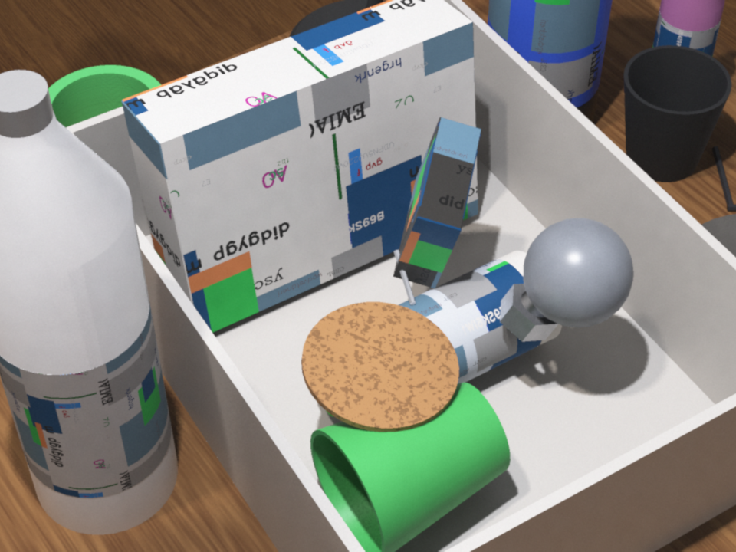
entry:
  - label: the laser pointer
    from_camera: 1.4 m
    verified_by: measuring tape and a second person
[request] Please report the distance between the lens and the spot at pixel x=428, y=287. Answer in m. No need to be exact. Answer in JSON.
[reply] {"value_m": 0.99}
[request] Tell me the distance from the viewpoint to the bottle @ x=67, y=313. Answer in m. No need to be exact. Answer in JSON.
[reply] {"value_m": 0.72}
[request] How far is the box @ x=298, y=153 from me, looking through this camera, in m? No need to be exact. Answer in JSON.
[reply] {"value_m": 0.91}
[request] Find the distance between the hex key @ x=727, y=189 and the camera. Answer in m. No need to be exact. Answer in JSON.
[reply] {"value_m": 1.06}
